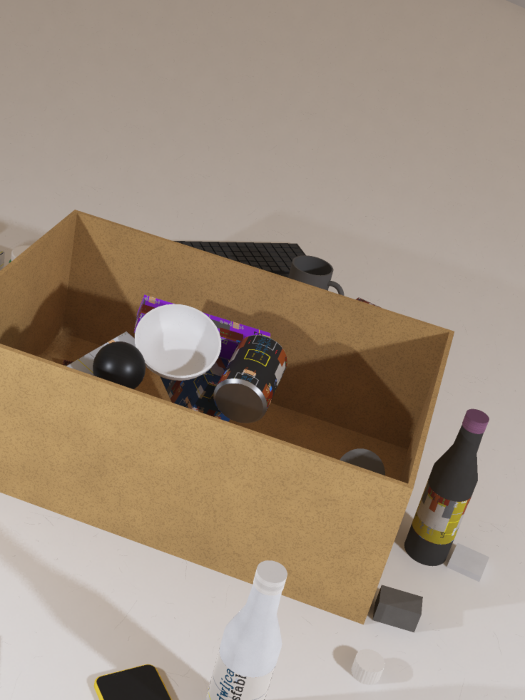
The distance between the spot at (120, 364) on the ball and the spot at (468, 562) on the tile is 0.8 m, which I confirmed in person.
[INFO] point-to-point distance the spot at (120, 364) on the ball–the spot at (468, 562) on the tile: 0.8 m
